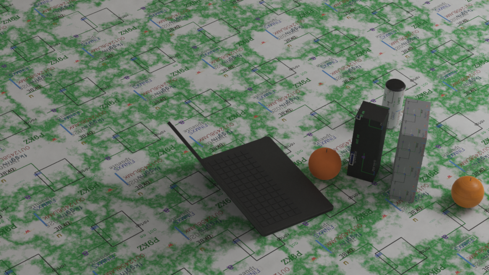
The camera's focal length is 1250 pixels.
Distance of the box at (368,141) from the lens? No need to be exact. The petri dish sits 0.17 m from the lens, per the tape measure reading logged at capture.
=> 3.1 m
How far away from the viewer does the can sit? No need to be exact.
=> 3.2 m
